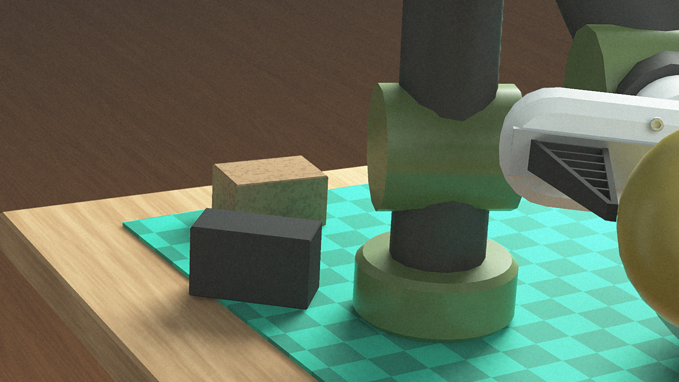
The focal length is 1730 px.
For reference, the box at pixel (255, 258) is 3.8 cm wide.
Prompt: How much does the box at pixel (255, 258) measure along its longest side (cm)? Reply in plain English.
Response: The span of the box at pixel (255, 258) along its longest direction is 5.5 centimetres.

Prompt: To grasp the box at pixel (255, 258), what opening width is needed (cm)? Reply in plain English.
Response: Width-wise, the box at pixel (255, 258) comes in at 3.8 centimetres.

